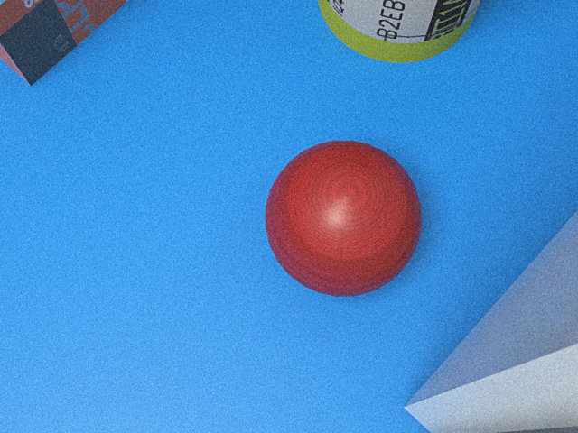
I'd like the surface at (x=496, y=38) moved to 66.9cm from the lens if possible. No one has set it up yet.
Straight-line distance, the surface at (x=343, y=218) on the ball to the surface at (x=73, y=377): 10.9cm.
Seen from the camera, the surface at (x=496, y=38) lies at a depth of 29.7cm.
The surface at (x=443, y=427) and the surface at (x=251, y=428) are 6.5cm apart.
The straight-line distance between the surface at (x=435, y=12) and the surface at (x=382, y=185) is 7.2cm.
